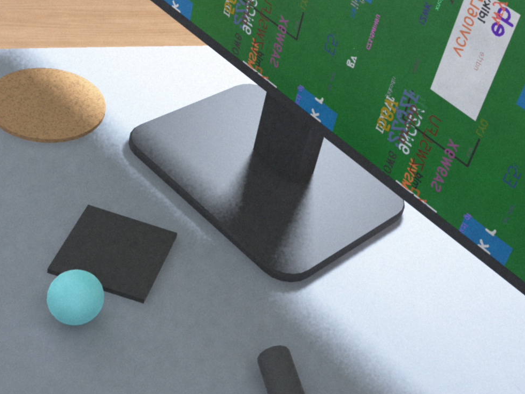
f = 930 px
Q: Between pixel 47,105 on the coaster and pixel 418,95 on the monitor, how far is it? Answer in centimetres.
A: Approx. 36.1 centimeters.
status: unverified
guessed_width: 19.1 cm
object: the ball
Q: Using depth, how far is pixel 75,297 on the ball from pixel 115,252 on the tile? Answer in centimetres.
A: Approx. 8.4 centimeters.
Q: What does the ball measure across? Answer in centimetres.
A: Approx. 3.9 centimeters.
